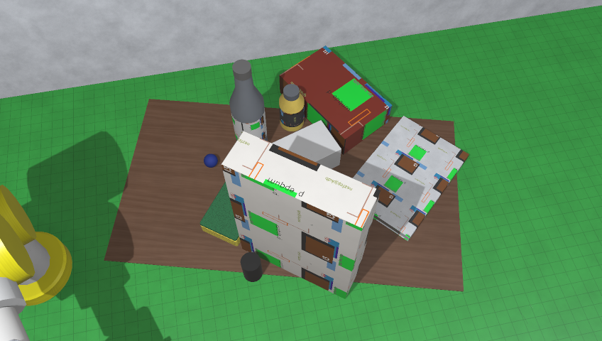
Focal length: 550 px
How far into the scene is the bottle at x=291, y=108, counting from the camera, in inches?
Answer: around 40.5 inches
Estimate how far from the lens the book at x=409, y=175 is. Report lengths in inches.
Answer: around 40.4 inches
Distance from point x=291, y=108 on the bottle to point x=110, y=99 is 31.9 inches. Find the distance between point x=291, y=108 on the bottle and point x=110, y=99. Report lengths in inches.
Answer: 31.9 inches
